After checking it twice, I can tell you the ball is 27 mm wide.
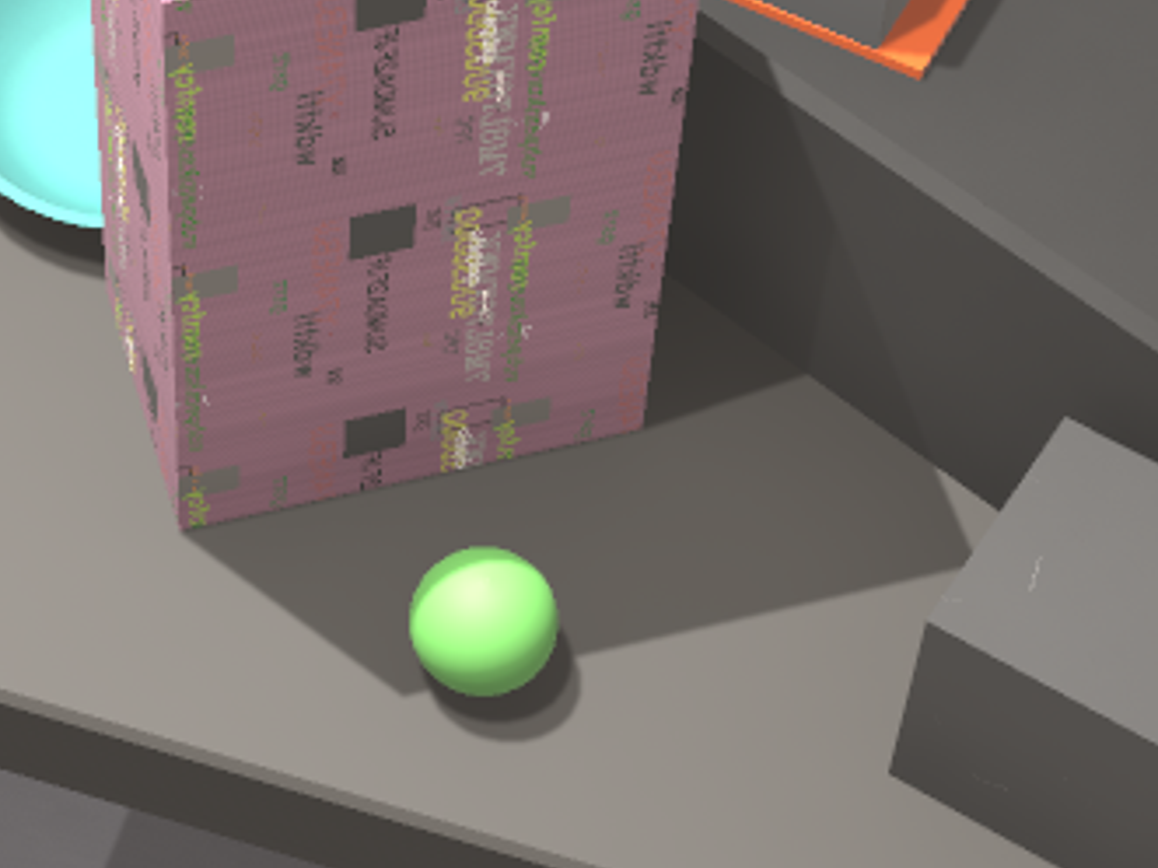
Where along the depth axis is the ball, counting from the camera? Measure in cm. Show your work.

Actual size = 2.7 cm, as given
Opposite edges: (411, 621), (554, 621)
Apparent size = 554 − 411 = 143 px
Focal length ≈ 3980 px
Distance = focal length × actual size ÷ apparent size = 3980 × 2.7 ÷ 143 = 75.1 cm
